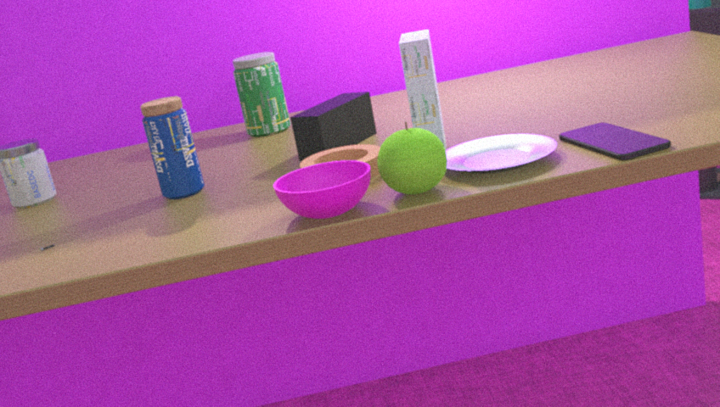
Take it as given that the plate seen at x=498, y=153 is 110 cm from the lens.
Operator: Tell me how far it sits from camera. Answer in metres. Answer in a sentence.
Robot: I'll go with the given 1.1 metres.
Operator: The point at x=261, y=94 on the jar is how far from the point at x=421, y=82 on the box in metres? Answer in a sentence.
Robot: I get 0.436 metres.
